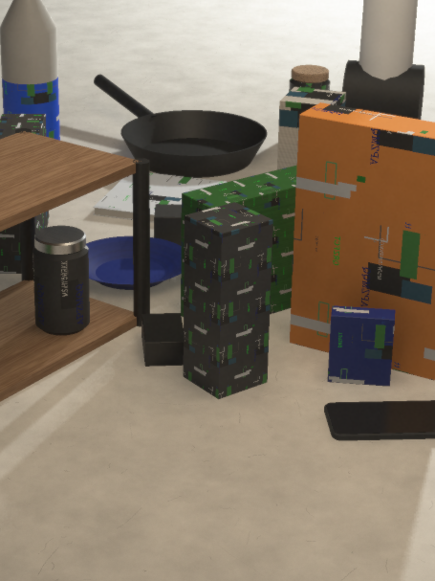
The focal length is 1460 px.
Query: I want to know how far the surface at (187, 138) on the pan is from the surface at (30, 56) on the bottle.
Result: They're about 0.37 m apart.
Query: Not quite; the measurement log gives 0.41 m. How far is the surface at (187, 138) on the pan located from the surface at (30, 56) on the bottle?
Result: Straight line: 0.41 m.
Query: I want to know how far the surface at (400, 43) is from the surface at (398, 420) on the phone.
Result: I get 0.83 m.
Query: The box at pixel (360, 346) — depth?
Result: The depth is 1.85 m.
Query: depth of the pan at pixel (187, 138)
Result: That's 2.76 m.
